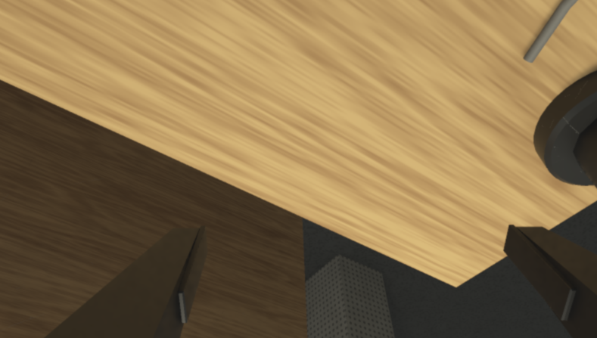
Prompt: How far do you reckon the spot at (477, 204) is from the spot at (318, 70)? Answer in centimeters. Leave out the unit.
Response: 17.9

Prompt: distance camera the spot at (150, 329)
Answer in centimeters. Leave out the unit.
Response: 6.6

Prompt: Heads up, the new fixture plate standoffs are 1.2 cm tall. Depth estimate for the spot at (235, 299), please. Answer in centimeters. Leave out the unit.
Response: 59.6

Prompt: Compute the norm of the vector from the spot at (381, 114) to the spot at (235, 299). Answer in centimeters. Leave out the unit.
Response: 39.5

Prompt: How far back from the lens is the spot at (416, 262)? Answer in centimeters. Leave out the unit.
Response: 40.5

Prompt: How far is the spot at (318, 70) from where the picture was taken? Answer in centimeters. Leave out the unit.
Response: 27.2

